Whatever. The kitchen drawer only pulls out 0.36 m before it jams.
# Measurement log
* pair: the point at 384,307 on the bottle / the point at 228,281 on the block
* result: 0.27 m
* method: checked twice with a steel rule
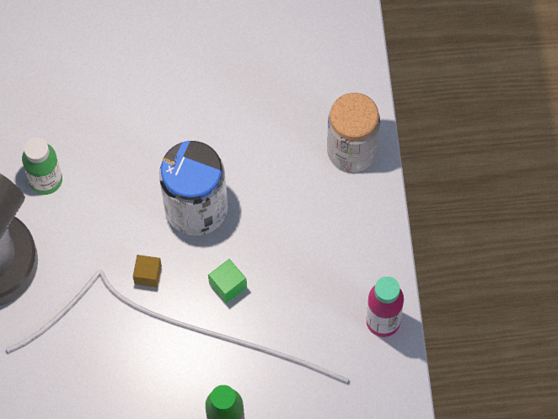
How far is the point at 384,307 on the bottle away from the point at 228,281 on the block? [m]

0.27

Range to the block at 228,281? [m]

3.16

